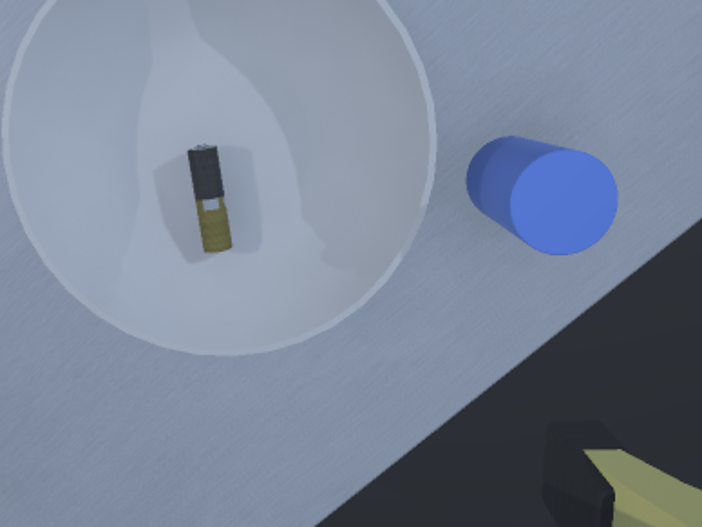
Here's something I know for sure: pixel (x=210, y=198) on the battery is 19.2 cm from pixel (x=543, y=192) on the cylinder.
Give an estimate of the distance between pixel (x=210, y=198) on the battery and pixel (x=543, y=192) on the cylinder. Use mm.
192 mm, as you mentioned.
